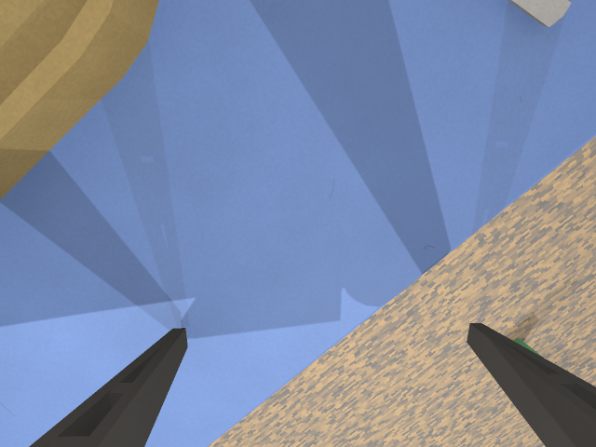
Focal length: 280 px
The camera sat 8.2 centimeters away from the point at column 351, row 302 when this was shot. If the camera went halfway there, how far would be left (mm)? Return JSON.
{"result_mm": 41}
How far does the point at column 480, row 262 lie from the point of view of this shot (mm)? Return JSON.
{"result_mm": 1006}
